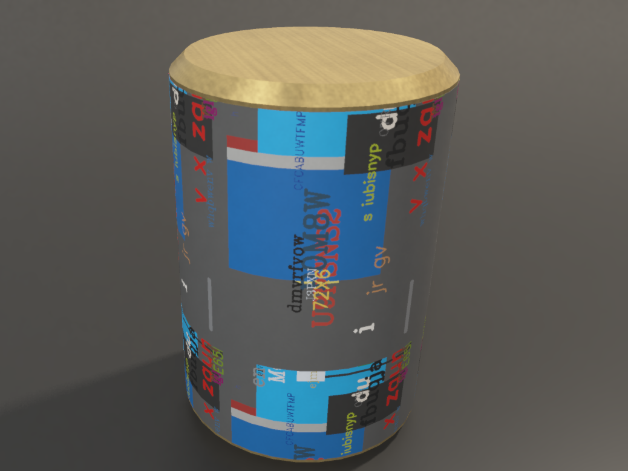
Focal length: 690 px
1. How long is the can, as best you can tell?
124 millimeters
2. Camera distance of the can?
159 millimeters
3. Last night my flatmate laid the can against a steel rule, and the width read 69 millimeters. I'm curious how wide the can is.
69 millimeters
